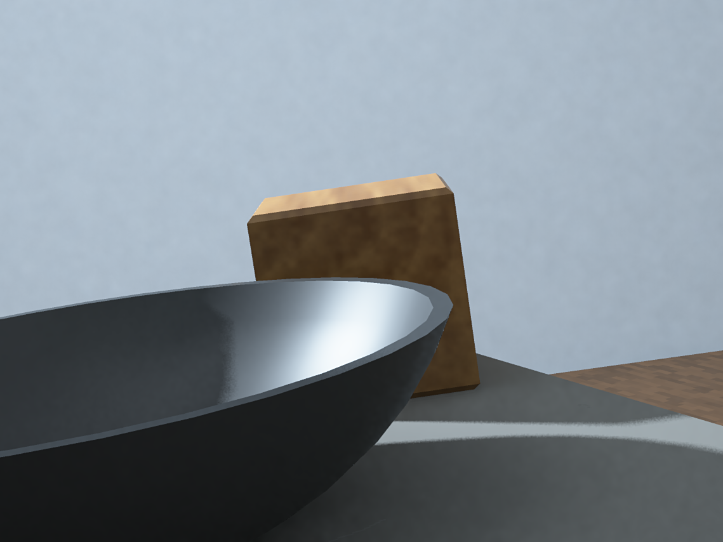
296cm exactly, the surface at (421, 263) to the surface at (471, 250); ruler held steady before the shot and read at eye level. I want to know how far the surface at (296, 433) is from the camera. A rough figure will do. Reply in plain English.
The range from the camera to the surface at (296, 433) is 18cm.
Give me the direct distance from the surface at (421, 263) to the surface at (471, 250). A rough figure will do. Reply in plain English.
A straight line from the surface at (421, 263) to the surface at (471, 250) would be 296cm long.
